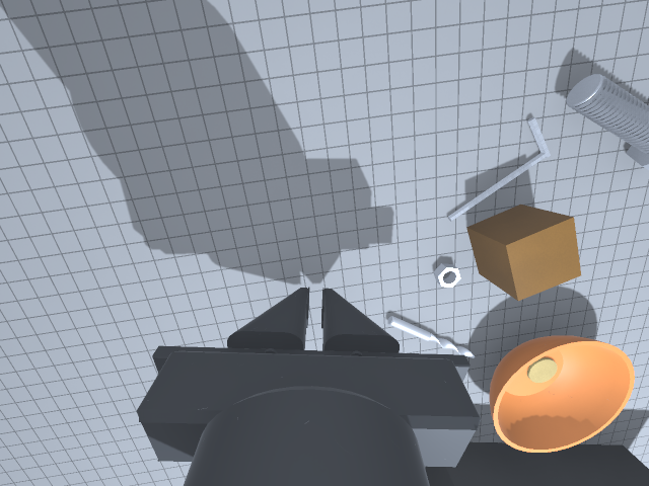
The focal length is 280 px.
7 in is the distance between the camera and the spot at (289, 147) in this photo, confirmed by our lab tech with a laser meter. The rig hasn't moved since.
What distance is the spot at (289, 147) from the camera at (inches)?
7 in
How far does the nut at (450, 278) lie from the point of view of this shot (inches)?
roughly 8 in
